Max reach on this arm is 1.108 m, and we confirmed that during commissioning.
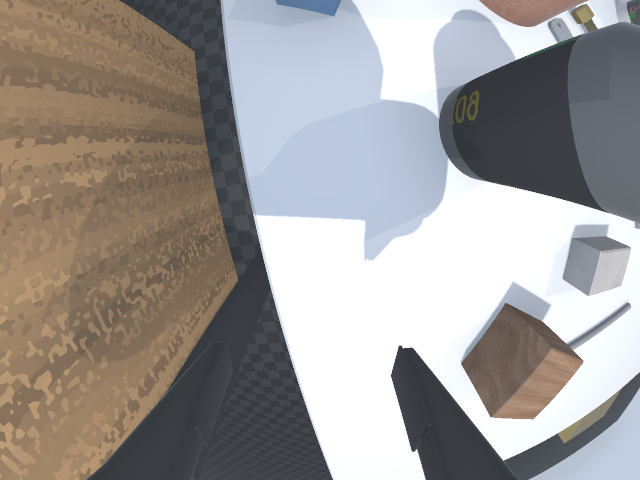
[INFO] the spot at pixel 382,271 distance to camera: 0.137 m
